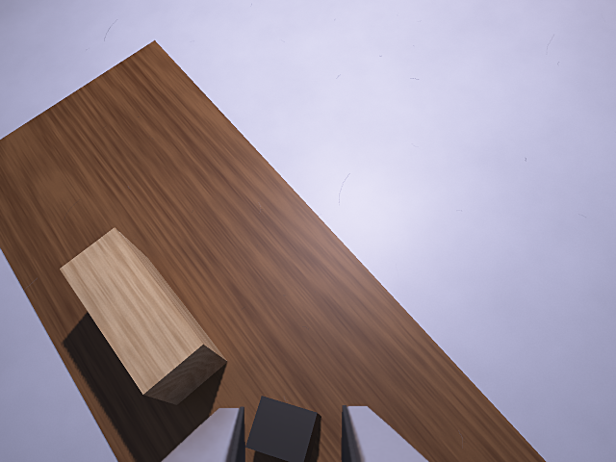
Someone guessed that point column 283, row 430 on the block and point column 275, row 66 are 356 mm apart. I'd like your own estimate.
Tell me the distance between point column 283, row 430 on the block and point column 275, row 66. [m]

0.312 meters.

